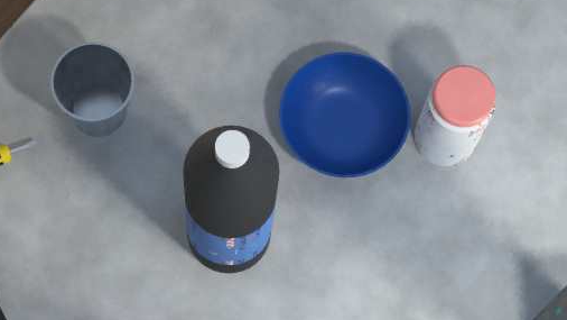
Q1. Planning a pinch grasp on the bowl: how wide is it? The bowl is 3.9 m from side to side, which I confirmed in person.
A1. I think there's been a mix-up: it looks like 0.14 m, not 3.9 m.

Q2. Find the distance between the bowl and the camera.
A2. 1.77 m.

